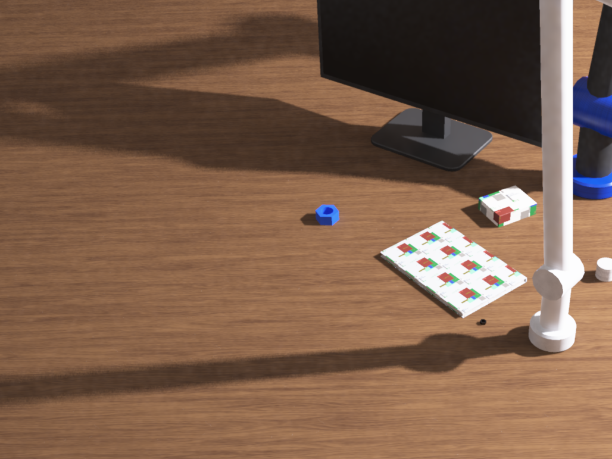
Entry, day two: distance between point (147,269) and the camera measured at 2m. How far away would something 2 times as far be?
4m
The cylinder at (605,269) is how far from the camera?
1.9m
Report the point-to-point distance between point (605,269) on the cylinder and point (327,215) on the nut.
0.5m
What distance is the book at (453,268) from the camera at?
1.9m
